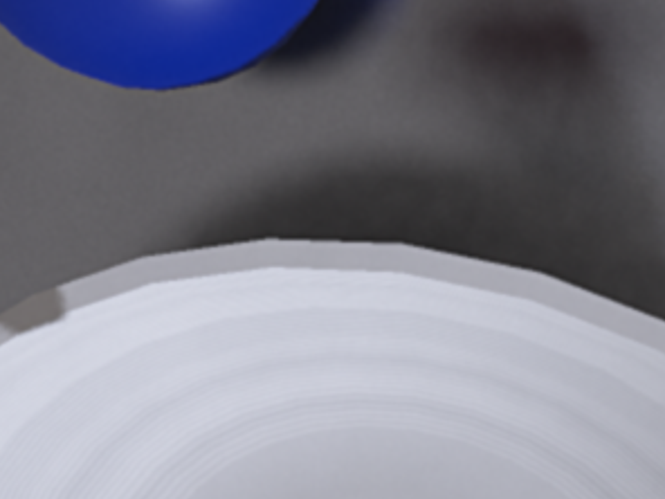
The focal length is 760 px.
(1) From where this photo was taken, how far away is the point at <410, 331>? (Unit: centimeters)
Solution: 9.7
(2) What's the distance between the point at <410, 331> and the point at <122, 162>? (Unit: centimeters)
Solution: 5.3
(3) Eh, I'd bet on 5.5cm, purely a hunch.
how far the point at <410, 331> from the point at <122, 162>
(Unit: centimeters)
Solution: 5.3
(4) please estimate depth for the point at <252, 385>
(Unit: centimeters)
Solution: 11.2
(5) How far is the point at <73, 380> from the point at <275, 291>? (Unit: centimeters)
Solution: 3.4
